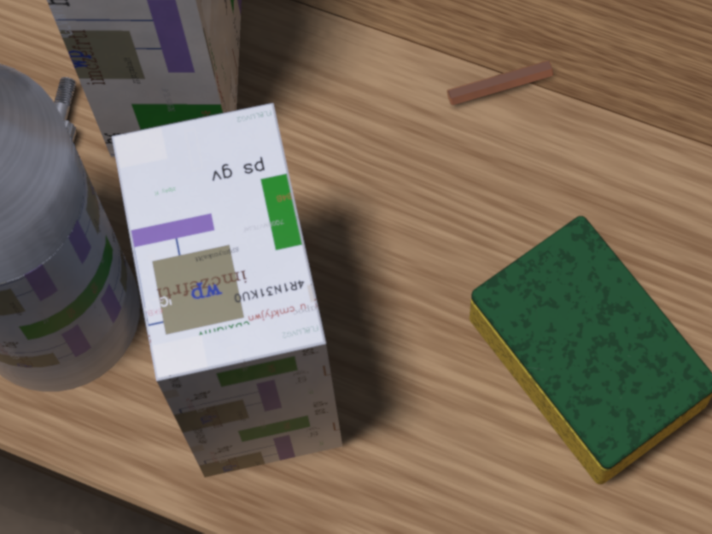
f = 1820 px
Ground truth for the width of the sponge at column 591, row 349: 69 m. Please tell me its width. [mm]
I think there's been a mix-up: it looks like 69 mm, not 69 m.
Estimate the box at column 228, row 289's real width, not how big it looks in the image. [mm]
61 mm.
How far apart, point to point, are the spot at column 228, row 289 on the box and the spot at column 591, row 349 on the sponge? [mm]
191 mm.
